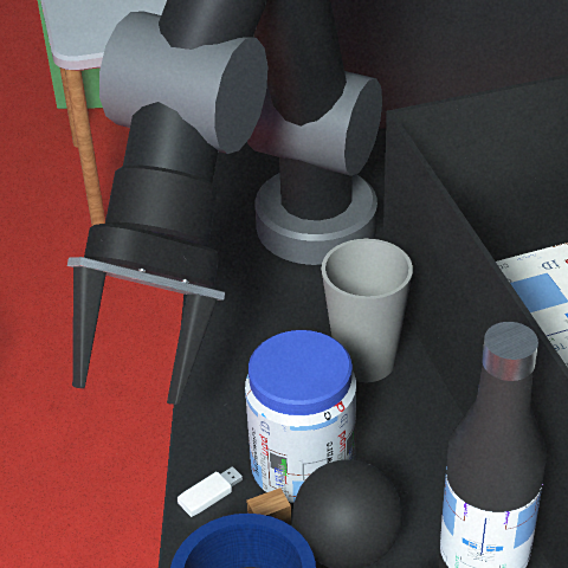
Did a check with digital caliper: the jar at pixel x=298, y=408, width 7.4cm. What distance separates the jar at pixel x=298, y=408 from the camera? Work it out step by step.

Real span = 7.4 cm (as stated)
Endpoints: (247, 416), (355, 416)
Span in pixels = 355 - 247 = 108 px
Focal length ≈ 1260 px
Distance = focal length · real span / span in pixels = 1260 · 7.4 / 108 = 86.3 cm
